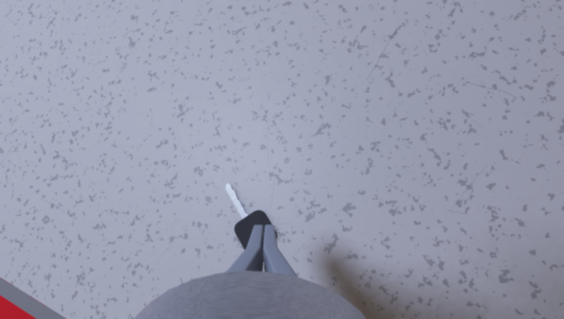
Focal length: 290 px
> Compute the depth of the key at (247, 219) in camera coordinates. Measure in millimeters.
226
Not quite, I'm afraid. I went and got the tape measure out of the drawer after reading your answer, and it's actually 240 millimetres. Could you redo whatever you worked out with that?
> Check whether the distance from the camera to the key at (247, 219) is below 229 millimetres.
no
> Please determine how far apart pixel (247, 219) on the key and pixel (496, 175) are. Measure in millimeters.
187
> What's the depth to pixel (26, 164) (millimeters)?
303
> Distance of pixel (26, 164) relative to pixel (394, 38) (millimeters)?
376
